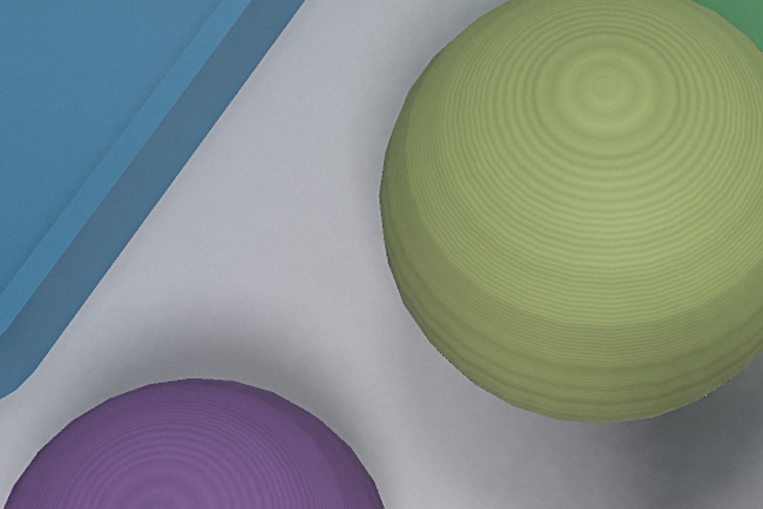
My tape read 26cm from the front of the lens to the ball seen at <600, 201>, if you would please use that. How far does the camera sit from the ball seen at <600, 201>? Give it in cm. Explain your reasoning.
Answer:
Depth ≈ 26.0 cm (from the question)
So the depth is 26.0 cm.
